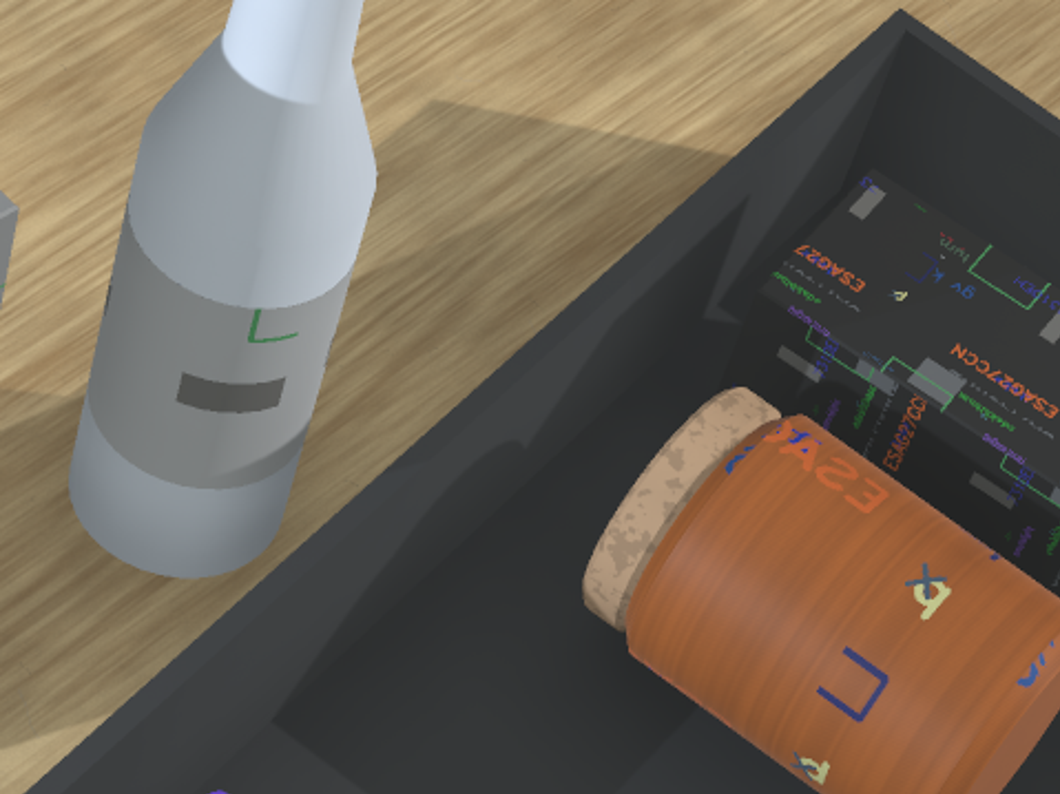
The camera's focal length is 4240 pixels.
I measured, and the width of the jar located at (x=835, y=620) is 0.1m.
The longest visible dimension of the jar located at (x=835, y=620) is 0.165m.
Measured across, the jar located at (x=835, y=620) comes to 0.1m.
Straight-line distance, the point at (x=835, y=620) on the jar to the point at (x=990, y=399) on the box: 0.119m.
